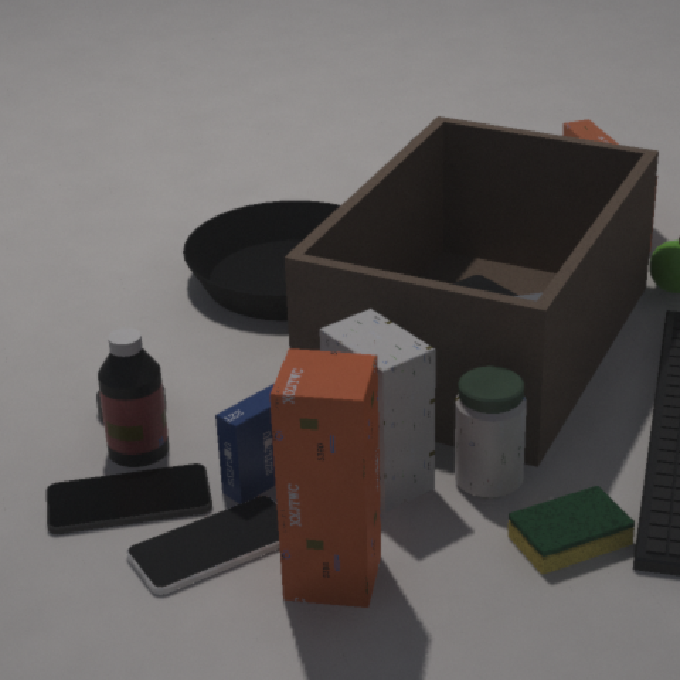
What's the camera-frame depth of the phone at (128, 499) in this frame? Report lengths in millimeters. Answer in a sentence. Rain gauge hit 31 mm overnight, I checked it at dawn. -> The camera sees the phone at (128, 499) at a depth of 1302 mm.
